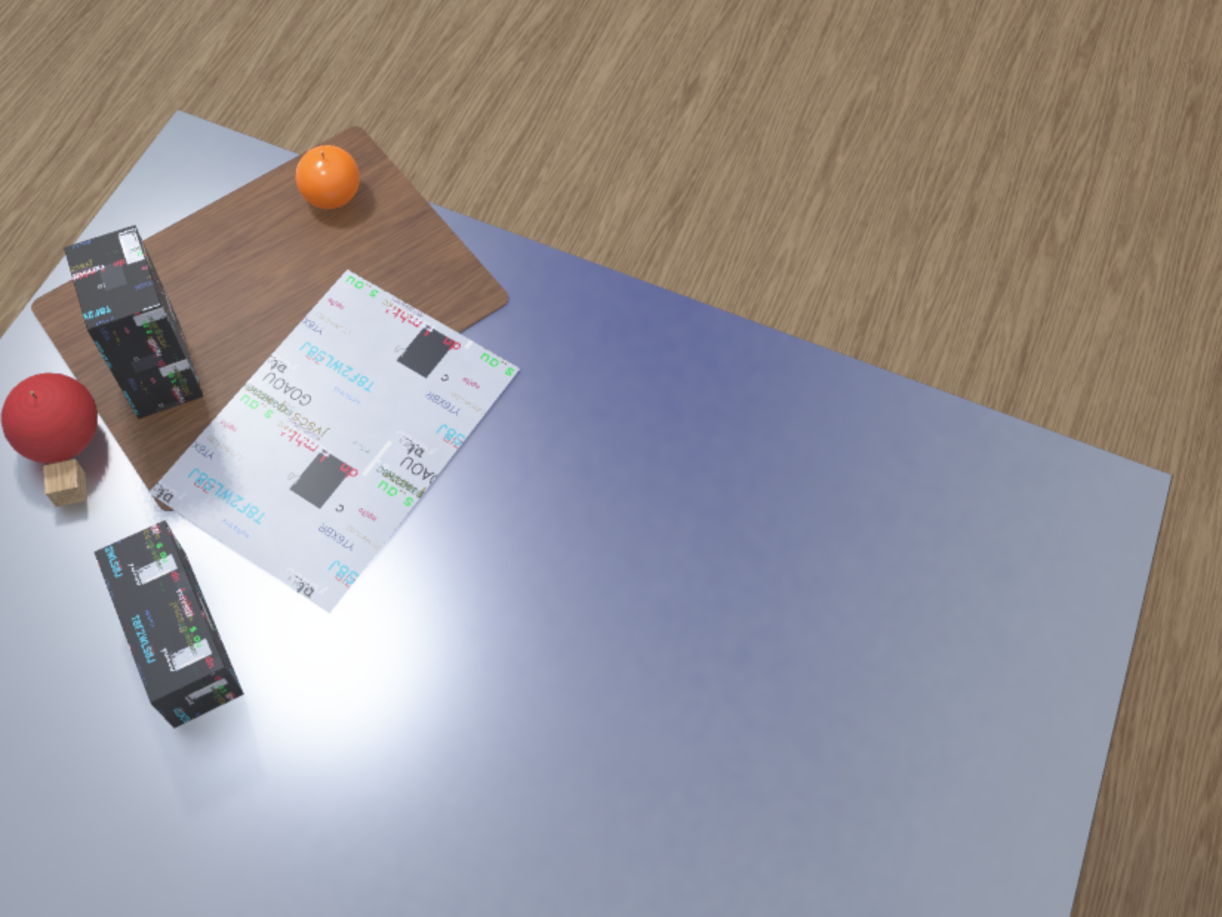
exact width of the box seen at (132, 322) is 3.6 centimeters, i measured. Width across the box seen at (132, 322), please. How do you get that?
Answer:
True size = 3.6 cm, as given
Answer: 3.6 cm
